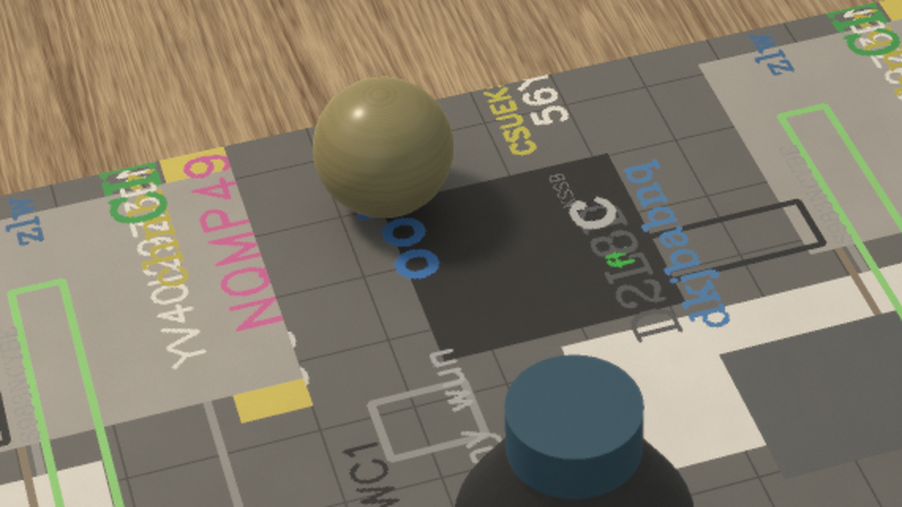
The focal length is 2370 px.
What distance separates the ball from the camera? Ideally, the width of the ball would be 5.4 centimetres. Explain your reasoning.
Physical size: about 4.2 cm
Opposite edges: (313, 147), (452, 147)
Size in the image = 452 - 313 = 139 px
Distance = focal length * physical size / size in the image = 2370 * 4.2 / 139 = 71.6 cm
